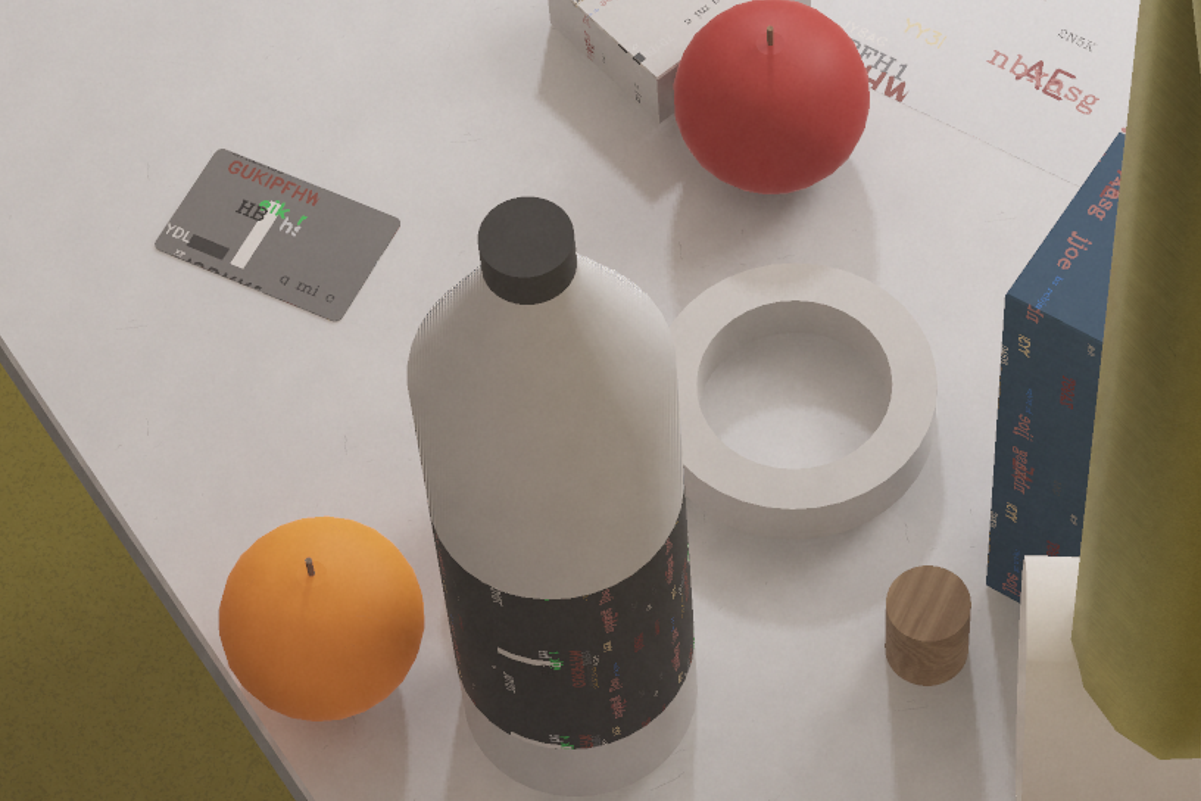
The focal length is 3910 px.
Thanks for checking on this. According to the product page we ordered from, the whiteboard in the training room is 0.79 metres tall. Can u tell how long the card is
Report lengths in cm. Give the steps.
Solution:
Depth ~ 158.2 cm
Edges: (186, 196), (370, 272)
Size in the image = sqrt((370 - 186)**2 + (272 - 196)**2) = 199 px
True size = depth * size in the image / focal length = 158.2 * 199 / 3910 = 8.1 cm
